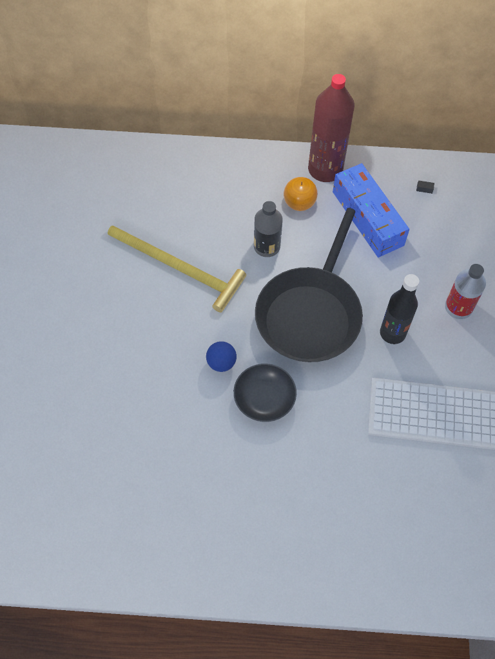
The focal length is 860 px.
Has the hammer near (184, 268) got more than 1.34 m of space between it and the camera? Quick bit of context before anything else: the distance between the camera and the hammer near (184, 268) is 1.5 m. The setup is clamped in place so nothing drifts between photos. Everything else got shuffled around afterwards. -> yes
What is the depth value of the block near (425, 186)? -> 1.59 m
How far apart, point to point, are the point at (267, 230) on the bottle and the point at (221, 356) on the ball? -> 0.24 m
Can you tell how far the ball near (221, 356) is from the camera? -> 1.39 m
